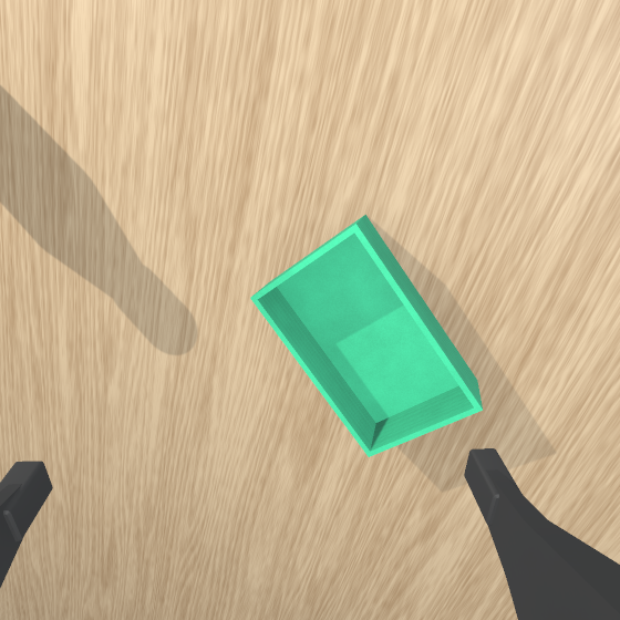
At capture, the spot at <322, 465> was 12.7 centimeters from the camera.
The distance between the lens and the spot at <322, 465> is 12.7 centimeters.
